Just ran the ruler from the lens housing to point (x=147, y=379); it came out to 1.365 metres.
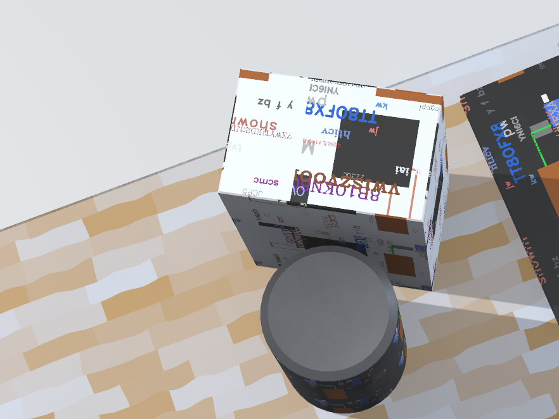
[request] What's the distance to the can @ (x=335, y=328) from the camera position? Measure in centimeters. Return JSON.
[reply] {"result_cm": 120.6}
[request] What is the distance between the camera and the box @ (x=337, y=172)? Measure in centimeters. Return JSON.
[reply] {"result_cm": 117.3}
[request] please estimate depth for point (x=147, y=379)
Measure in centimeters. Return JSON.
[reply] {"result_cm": 136.5}
